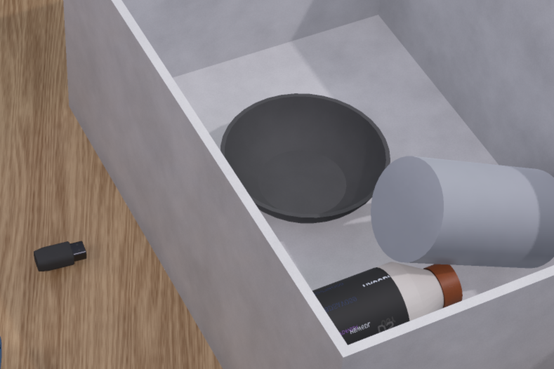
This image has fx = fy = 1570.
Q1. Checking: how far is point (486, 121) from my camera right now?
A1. Estimated at 111.5 centimetres.

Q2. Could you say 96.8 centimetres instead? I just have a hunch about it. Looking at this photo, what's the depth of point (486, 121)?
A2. Somewhere near 111.5 centimetres.

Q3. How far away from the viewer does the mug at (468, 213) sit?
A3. 95.7 centimetres from the camera.

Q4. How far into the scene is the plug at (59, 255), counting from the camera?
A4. Somewhere near 102.8 centimetres.

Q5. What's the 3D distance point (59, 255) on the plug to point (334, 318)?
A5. About 19.5 centimetres, straight-line.

